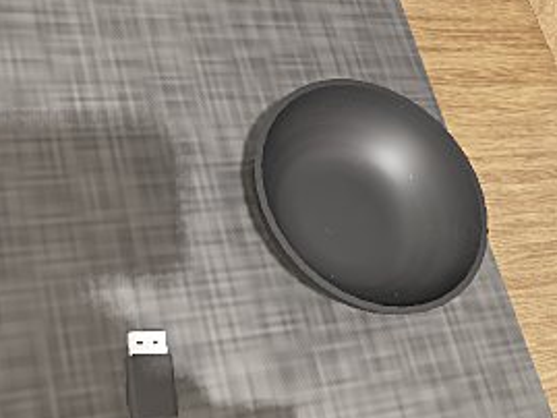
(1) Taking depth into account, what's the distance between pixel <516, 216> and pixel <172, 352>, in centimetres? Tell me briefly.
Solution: Around 120.6 cm.
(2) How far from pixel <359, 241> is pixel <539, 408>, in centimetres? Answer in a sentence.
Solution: That's roughly 11.1 cm.
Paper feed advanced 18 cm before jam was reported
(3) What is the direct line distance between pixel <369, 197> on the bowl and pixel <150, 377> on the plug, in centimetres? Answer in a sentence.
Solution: It's about 13.9 cm.
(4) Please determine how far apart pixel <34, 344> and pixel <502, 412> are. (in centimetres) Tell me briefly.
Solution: About 20.3 cm.
